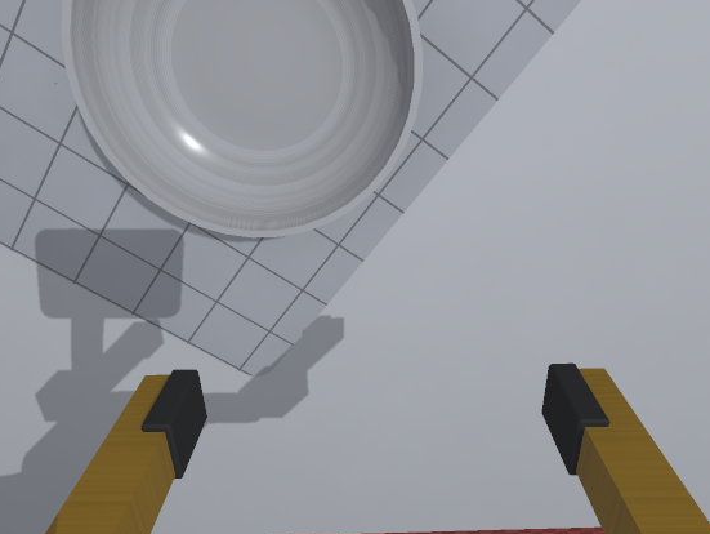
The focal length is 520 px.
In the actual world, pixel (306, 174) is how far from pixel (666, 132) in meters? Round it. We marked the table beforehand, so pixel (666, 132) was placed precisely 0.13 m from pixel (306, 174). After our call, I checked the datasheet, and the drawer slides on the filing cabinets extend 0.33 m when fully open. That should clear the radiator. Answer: Using the given value, 0.13 m.
